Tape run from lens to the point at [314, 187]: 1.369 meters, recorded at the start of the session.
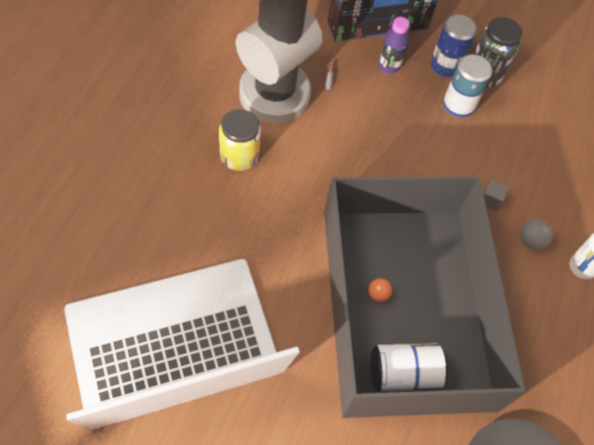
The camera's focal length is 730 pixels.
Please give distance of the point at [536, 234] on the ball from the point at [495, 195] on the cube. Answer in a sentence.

The direct distance between the point at [536, 234] on the ball and the point at [495, 195] on the cube works out to 0.107 meters.

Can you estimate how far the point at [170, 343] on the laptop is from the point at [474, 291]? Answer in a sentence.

Between the point at [170, 343] on the laptop and the point at [474, 291], the distance is 0.535 meters.

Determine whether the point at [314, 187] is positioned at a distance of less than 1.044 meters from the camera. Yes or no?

No.

